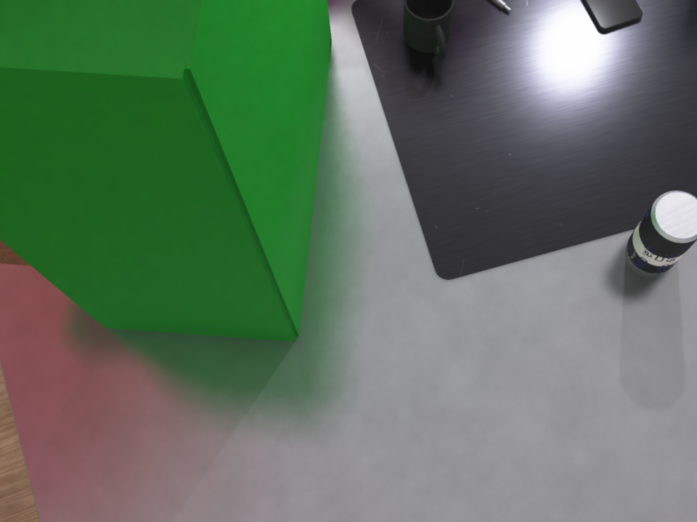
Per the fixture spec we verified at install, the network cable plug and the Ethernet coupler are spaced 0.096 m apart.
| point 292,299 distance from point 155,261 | 0.223 m |
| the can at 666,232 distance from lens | 1.006 m |
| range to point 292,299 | 1.034 m |
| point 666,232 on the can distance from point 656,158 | 0.198 m |
